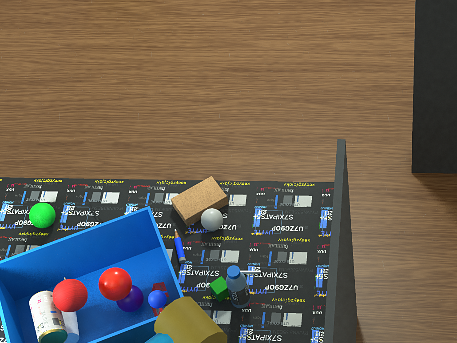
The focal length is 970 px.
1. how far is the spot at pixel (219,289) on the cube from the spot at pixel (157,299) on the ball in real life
roughly 0.17 meters
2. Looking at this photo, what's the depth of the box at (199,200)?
Looks like 2.49 meters.
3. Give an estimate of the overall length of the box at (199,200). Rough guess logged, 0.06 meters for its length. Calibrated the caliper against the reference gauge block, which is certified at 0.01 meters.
0.13 meters, roughly.
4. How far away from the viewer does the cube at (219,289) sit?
2.33 meters, roughly.
